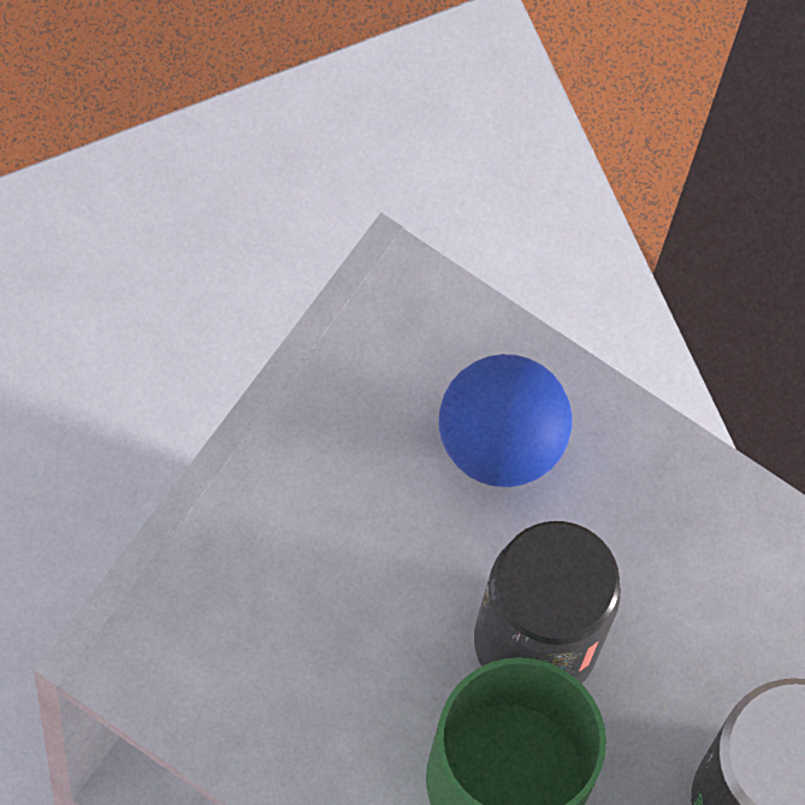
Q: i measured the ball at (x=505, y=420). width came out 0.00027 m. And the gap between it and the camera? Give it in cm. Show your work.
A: 0.00027 m can't be right, so I'll go by the picture.
Physical span ≈ 6.5 cm
Opposite edges: (445, 447), (564, 394)
Apparent span = √((564 - 445)² + (447 - 394)²) = 130 px
Focal length ≈ 3630 px
Depth = focal length × physical span / apparent span = 3630 × 6.5 / 130 = 181.5 cm
